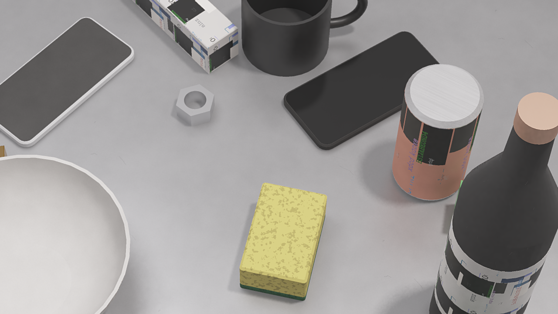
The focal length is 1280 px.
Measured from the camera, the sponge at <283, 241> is 108 centimeters away.
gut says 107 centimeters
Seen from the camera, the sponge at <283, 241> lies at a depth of 108 centimeters.
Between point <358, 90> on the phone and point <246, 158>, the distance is 13 centimeters.
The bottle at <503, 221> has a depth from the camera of 90 centimeters.
